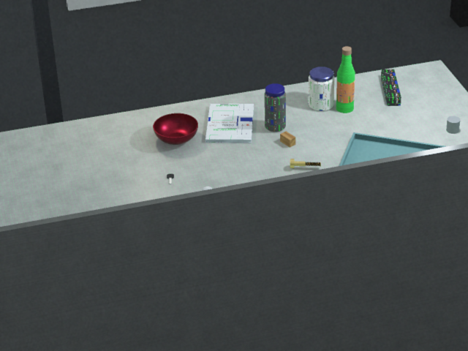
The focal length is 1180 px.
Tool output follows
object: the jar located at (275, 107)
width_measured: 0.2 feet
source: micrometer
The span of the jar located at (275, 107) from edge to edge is 0.2 feet.
